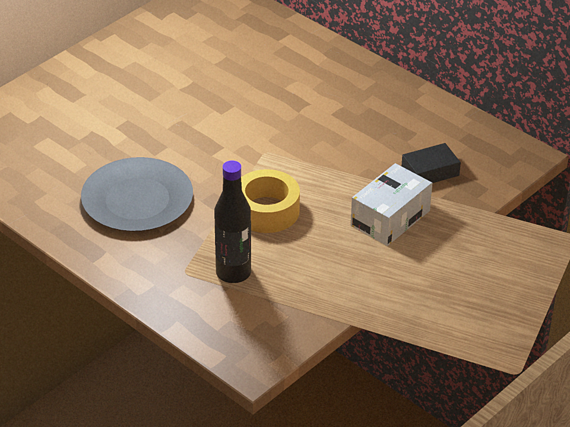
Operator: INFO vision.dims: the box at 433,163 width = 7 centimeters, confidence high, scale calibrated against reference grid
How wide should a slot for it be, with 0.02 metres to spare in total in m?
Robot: It works out to 0.09 metres.
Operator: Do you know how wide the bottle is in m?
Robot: 0.05 metres
